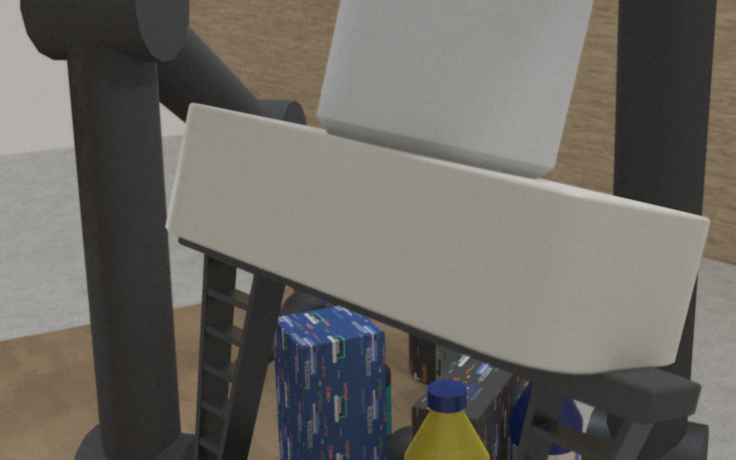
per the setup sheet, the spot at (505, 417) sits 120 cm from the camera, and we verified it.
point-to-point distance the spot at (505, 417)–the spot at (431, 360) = 42 cm.
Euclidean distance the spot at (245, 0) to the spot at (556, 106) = 724 cm.
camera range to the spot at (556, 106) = 26 cm.
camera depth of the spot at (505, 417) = 120 cm.
